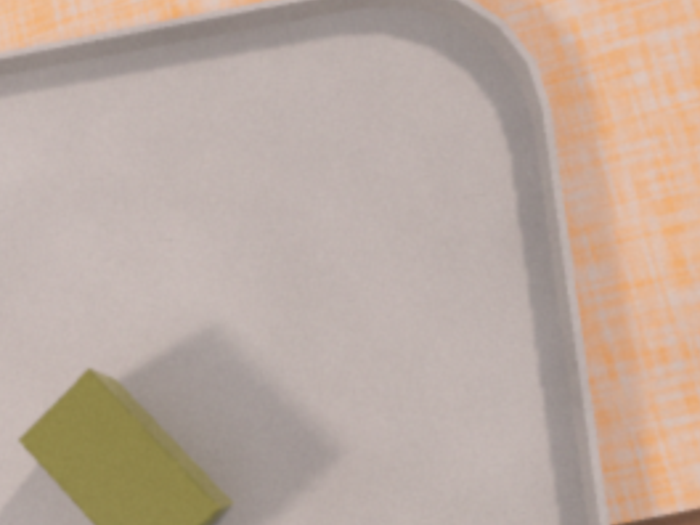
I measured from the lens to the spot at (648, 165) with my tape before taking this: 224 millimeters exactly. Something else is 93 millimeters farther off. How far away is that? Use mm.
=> 317 millimeters
